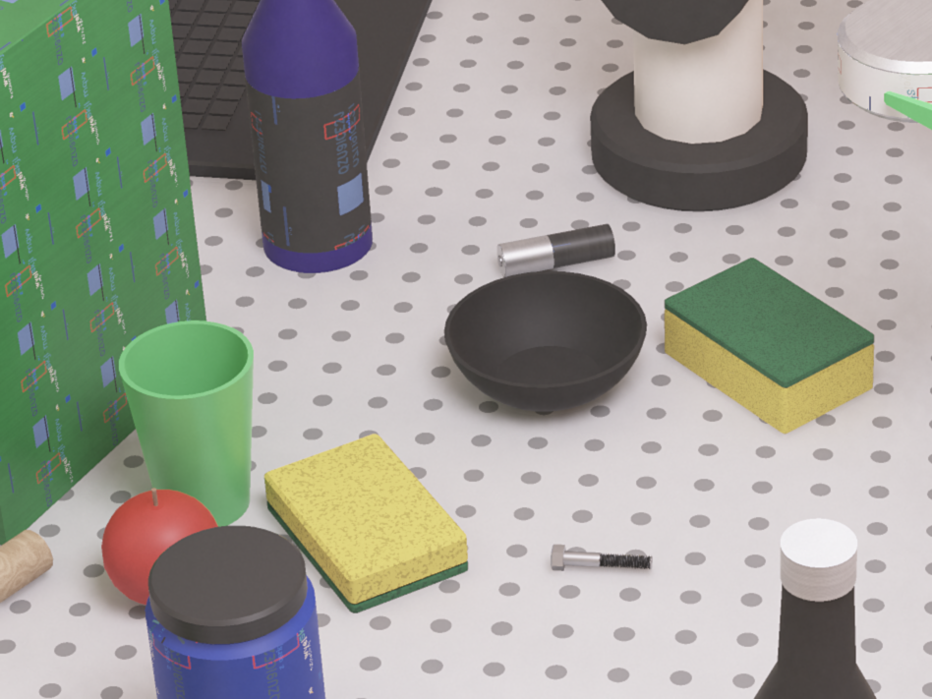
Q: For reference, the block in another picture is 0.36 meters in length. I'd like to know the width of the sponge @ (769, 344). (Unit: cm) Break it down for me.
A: Depth ≈ 181.0 cm
Edges: (732, 398), (804, 290)
Apparent size = sqrt((804 - 732)^2 + (398 - 290)^2) = 130 px
Focal length ≈ 3140 px
Real size = depth * apparent size / focal length = 181.0 * 130 / 3140 = 7.5 cm
